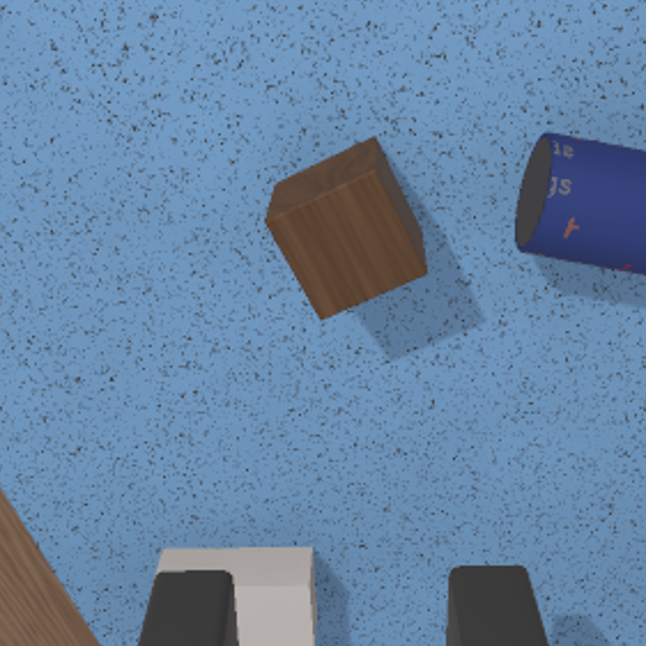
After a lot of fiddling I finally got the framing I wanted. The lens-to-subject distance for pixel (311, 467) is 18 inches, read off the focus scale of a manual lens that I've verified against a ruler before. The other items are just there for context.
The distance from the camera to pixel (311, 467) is 18 inches.
